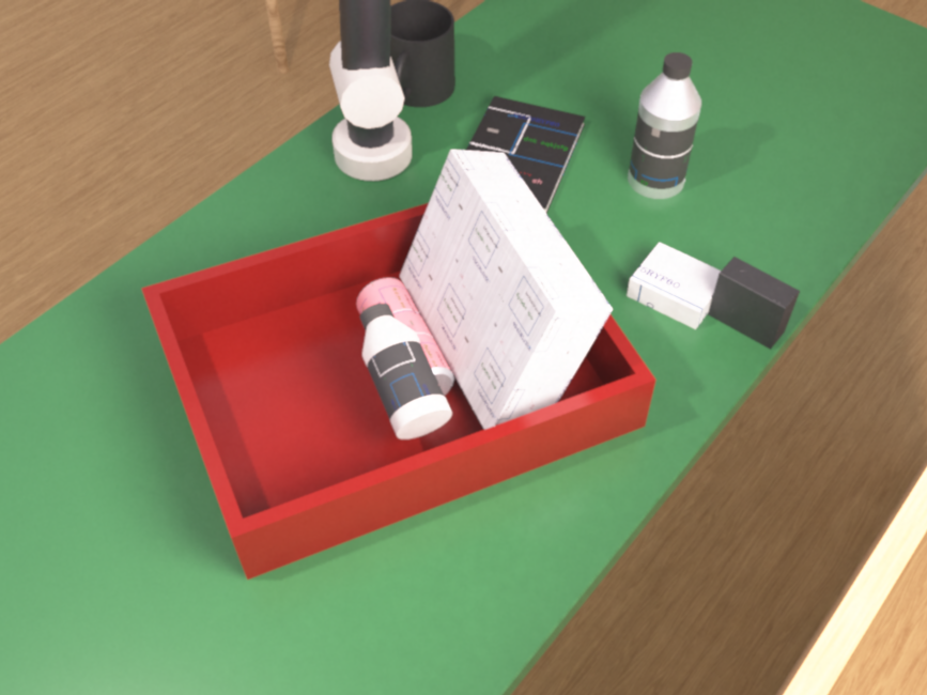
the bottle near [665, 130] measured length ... 168 mm.
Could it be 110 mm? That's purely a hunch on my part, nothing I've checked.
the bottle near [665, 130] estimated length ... 168 mm.
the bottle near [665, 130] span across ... 65 mm.
